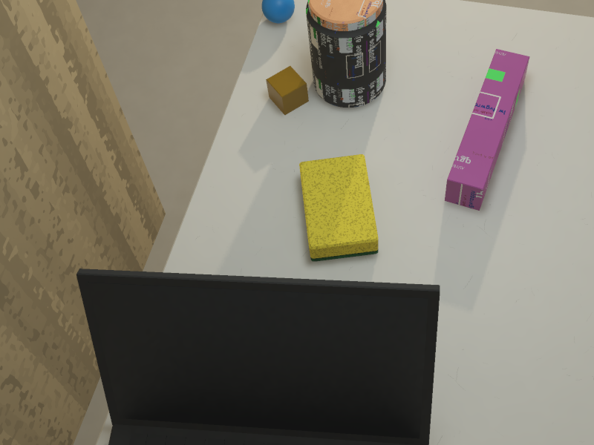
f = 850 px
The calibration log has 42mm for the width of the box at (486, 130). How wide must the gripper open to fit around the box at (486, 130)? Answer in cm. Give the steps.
Real span ≈ 4.2 cm (given)
No estimate is needed, so the answer is 4.2 cm.
